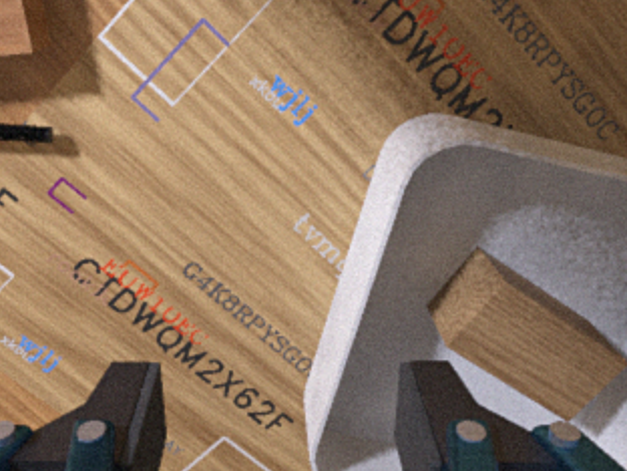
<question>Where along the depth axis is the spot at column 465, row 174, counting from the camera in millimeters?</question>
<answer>298 millimetres</answer>
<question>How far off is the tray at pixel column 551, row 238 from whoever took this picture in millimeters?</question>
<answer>315 millimetres</answer>
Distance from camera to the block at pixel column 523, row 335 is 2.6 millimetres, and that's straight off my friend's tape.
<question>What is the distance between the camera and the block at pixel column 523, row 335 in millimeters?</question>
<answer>It looks closer to 291 millimetres, so I'd double-check that 2.6 millimetres.</answer>
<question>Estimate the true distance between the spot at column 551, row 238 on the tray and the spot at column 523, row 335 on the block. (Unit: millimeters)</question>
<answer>54 millimetres</answer>
